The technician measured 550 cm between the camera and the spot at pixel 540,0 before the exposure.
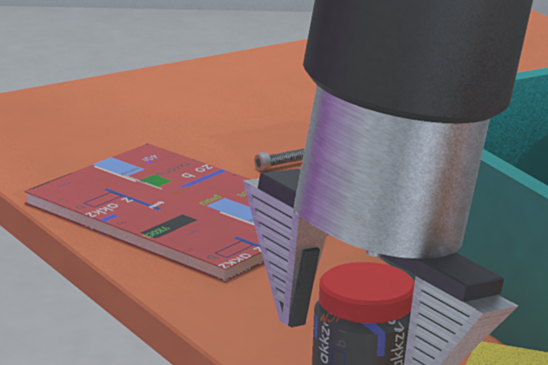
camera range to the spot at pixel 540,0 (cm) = 550
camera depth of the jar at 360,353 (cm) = 141.1
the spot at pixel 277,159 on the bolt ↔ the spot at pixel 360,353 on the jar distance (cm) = 54
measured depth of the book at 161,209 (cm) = 180.4
